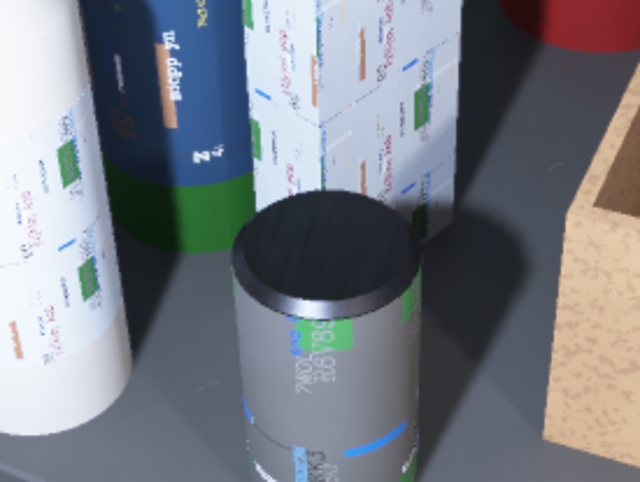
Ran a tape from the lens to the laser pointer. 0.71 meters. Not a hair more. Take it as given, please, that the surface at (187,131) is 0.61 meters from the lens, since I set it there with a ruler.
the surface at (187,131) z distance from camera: 0.61 meters.
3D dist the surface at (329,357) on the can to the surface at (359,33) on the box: 0.13 meters.
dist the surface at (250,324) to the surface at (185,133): 0.14 meters.
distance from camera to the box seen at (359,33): 0.55 meters.
